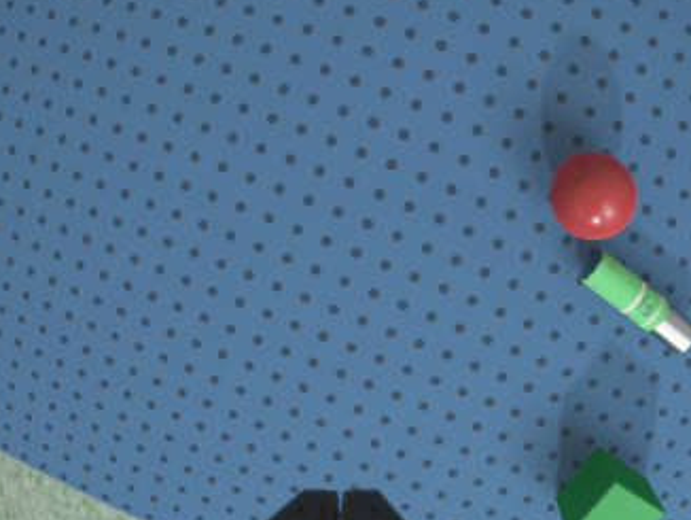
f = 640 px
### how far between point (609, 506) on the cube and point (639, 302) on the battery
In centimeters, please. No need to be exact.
10 centimeters.

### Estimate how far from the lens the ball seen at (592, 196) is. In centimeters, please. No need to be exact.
25 centimeters.

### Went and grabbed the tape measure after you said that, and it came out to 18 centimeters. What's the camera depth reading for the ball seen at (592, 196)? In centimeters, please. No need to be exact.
18 centimeters.

